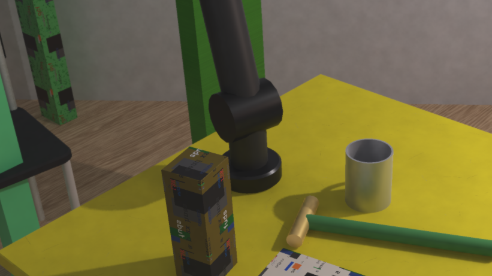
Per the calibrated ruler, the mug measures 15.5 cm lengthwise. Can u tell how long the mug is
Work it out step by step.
True span = 15.5 cm (from the question)
Answer: 15.5 cm
